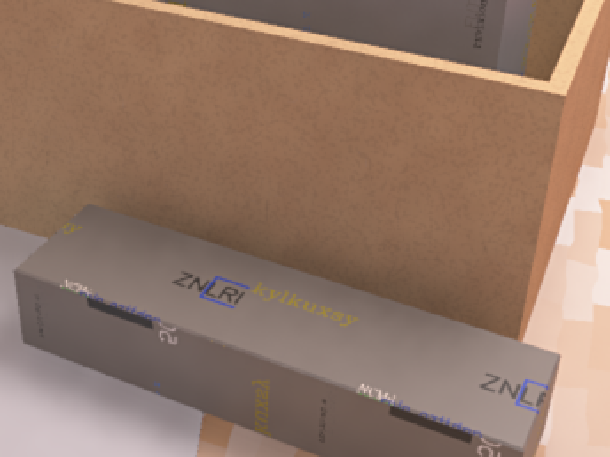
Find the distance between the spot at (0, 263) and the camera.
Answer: About 45.9 cm.
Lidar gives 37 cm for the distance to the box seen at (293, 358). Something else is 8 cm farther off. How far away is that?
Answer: Going by the figure you gave, it's 45 cm.
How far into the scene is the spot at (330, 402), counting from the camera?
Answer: The camera is 36.7 cm from the spot at (330, 402).
